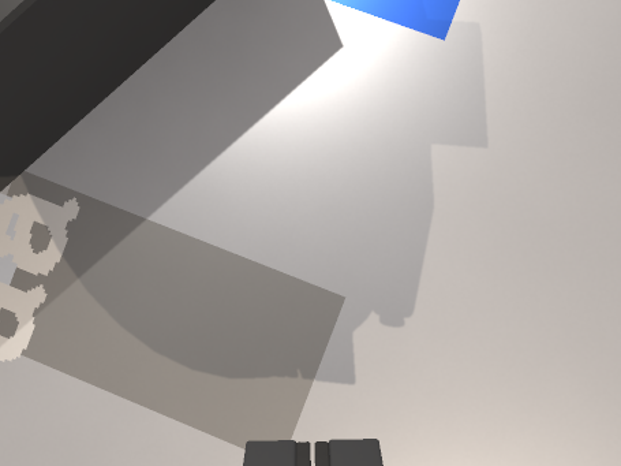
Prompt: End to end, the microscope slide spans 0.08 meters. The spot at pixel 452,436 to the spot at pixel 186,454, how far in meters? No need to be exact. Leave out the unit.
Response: 0.05

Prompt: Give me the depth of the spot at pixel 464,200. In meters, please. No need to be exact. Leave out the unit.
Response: 0.13

